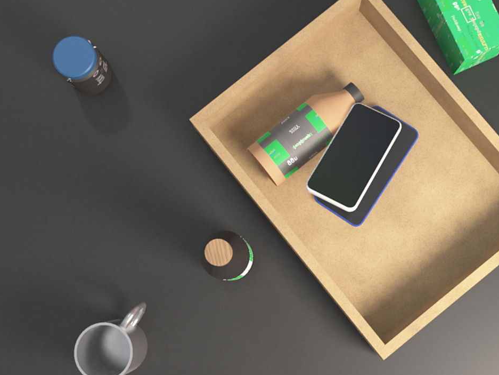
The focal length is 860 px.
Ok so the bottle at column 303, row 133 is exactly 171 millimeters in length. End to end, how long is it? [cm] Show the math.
Physical size = 17.1 cm, as given
There's nothing to calculate: the length is 17.1 cm.
